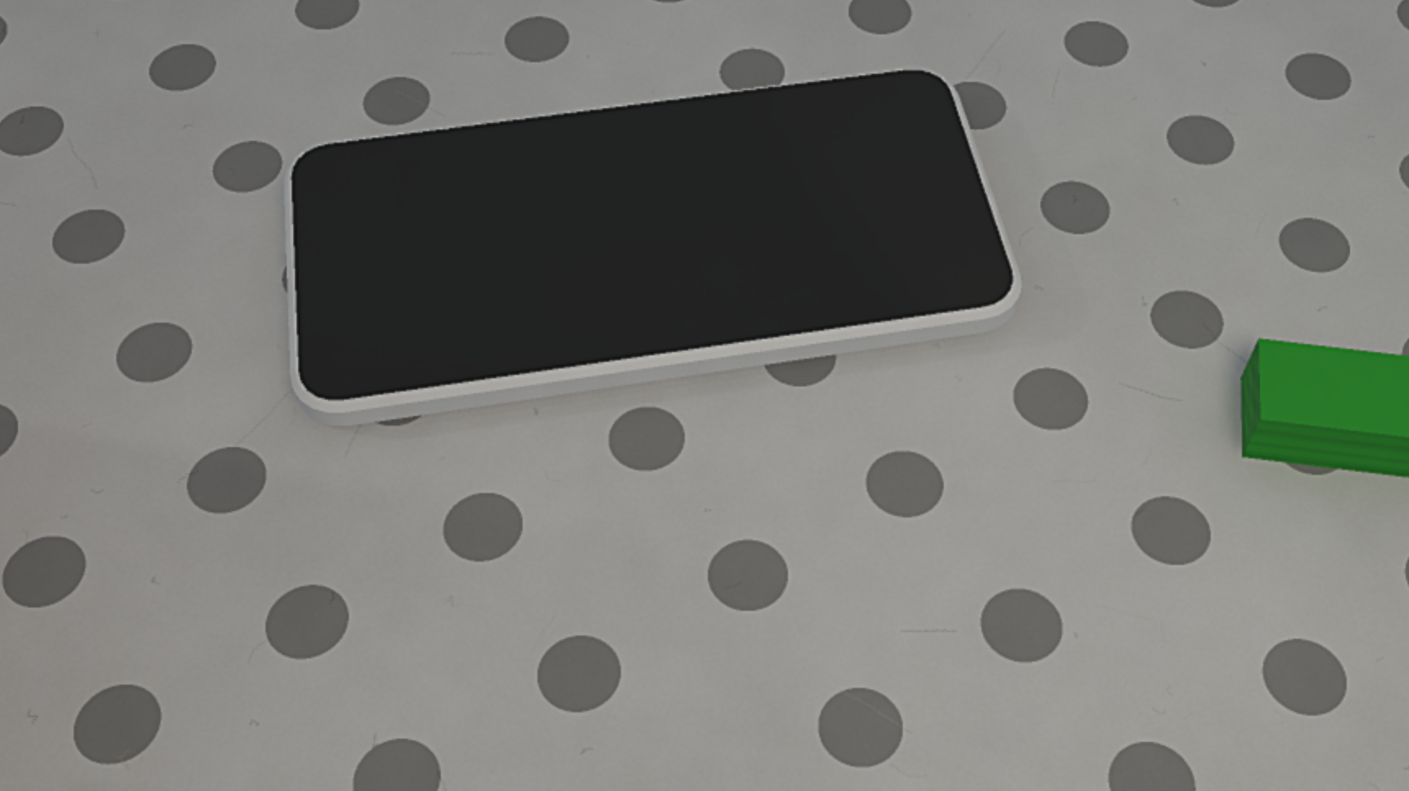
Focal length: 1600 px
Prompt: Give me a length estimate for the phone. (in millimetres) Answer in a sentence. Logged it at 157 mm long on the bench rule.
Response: The answer is 157 mm.

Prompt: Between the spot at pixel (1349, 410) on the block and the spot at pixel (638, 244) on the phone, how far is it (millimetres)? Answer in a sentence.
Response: It comes to 154 mm.

